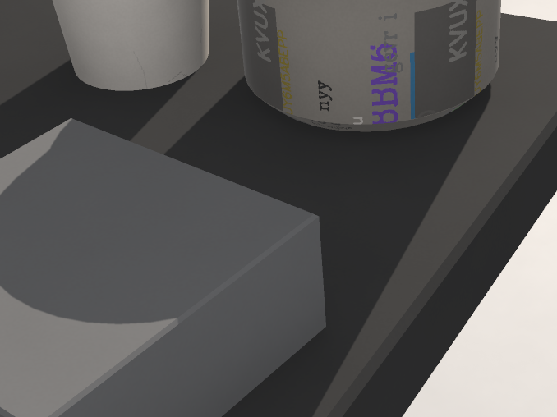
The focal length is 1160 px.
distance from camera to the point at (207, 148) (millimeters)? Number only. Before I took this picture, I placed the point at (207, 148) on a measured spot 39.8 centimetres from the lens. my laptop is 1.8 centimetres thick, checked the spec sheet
398
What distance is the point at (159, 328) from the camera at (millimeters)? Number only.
259
